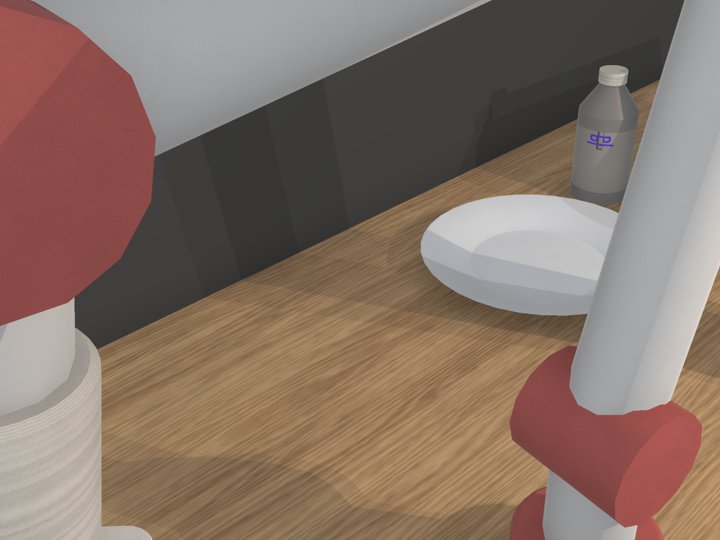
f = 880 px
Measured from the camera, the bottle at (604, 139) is 95 cm away.
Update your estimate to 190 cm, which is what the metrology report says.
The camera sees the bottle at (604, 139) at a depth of 190 cm.
